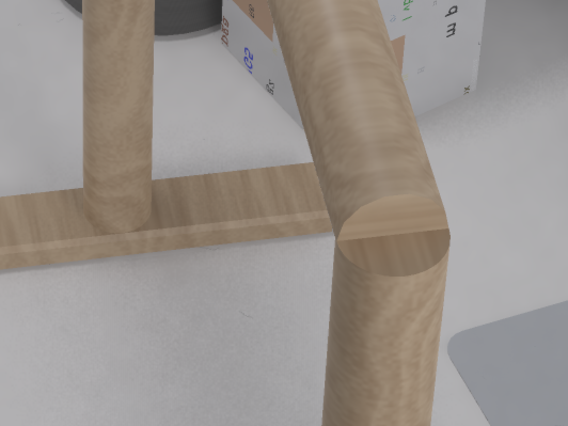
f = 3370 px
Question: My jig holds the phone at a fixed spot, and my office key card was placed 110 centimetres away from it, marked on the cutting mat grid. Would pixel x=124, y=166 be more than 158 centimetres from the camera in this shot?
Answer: No.

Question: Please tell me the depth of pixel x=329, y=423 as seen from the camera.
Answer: Around 79 centimetres.

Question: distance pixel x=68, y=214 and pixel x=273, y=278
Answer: Around 8 centimetres.

